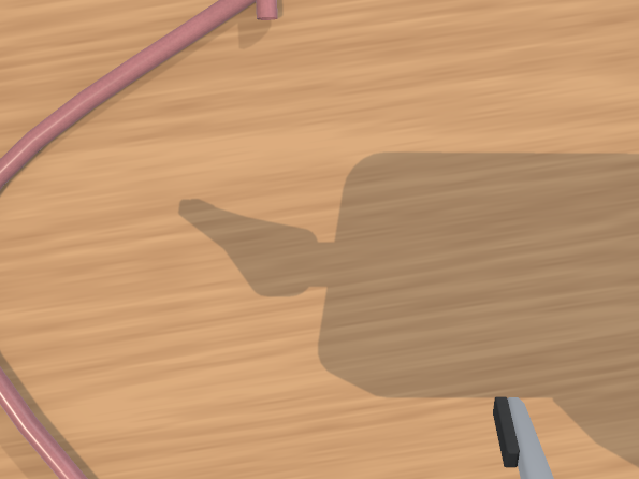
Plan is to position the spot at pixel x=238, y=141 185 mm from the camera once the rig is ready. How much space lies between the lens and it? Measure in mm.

249 mm

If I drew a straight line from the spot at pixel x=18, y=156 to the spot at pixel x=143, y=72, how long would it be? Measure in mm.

43 mm

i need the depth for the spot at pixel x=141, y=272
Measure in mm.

254 mm

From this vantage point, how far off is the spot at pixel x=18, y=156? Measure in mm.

245 mm

